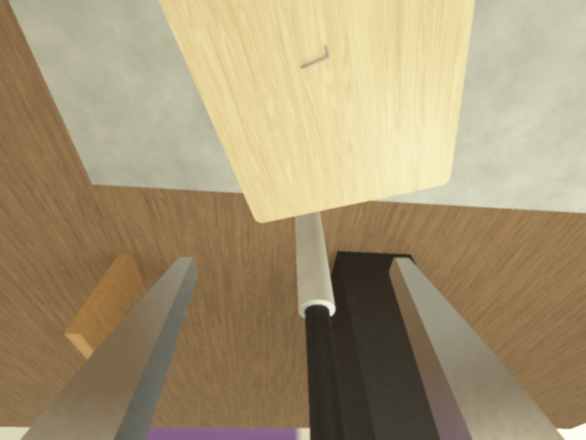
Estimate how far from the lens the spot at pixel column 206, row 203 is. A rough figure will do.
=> 129 cm
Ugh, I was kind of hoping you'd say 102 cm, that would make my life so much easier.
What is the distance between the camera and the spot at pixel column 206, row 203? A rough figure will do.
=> 129 cm
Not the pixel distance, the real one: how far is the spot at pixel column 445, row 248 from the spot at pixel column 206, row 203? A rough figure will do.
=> 134 cm
